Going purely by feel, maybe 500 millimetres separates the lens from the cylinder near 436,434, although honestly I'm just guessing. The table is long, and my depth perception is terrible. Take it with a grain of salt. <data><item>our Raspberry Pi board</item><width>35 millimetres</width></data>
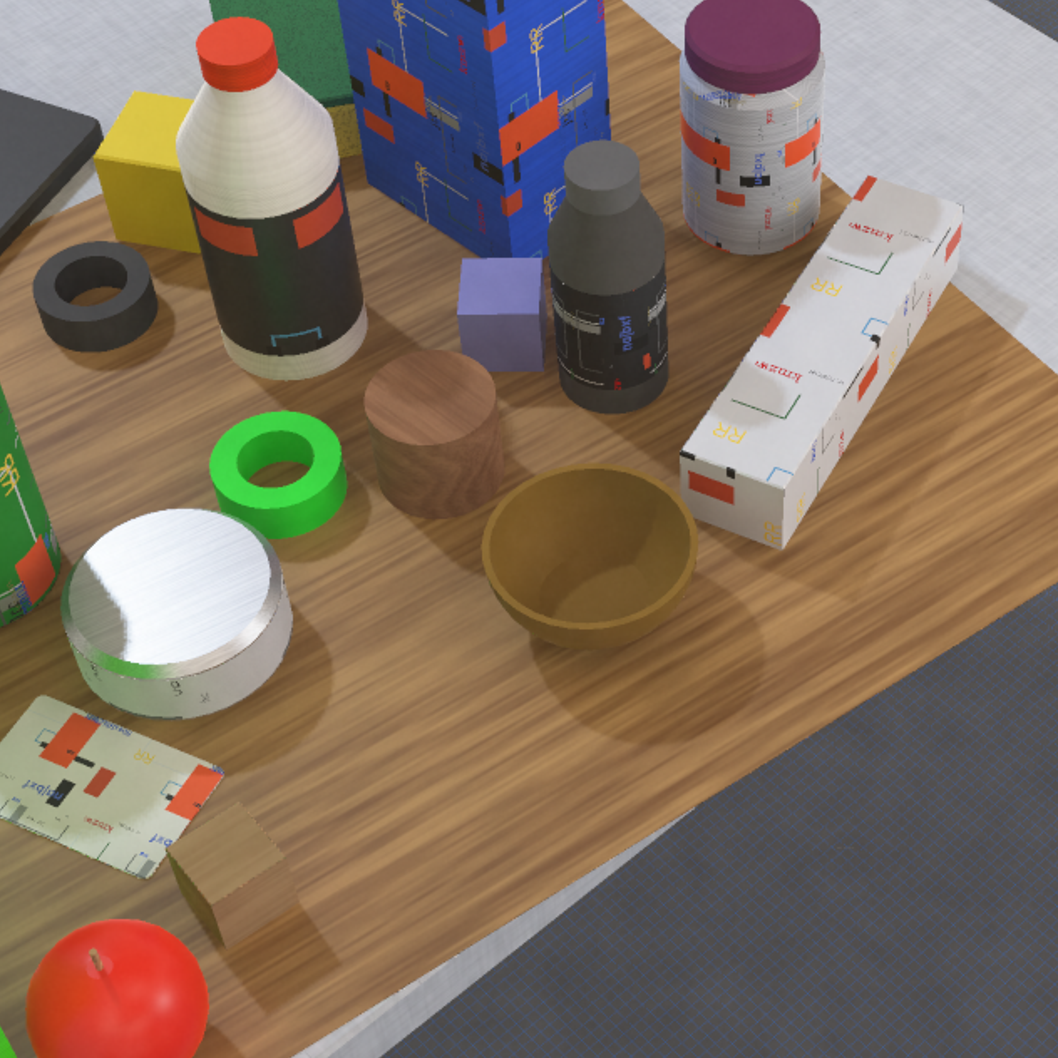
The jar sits 965 millimetres from the camera.
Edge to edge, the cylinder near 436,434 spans 51 millimetres.
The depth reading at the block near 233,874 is 796 millimetres.
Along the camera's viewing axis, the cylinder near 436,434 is 906 millimetres out.
